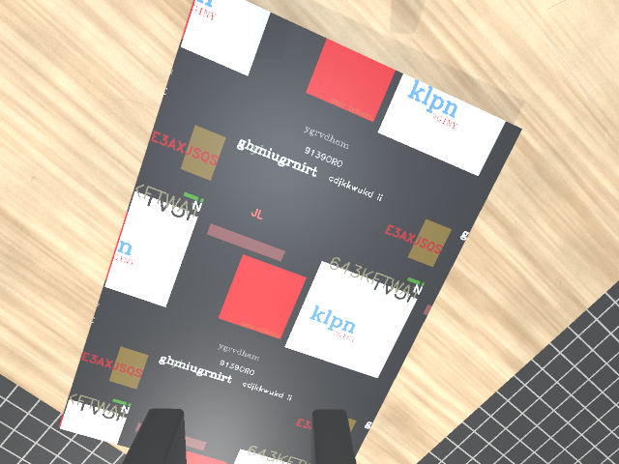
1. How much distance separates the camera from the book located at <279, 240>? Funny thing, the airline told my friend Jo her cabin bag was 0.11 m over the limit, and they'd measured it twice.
0.192 m
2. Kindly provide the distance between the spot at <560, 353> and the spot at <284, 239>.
0.173 m
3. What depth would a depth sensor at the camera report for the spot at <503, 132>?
0.187 m
